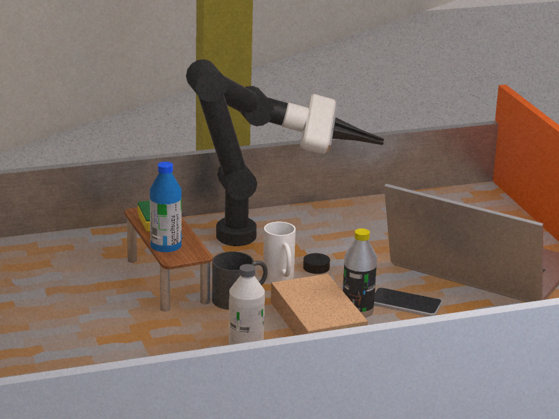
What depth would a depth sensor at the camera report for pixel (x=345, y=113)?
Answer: 20.6 feet
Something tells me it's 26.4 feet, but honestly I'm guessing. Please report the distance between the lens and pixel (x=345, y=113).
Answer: 20.6 feet
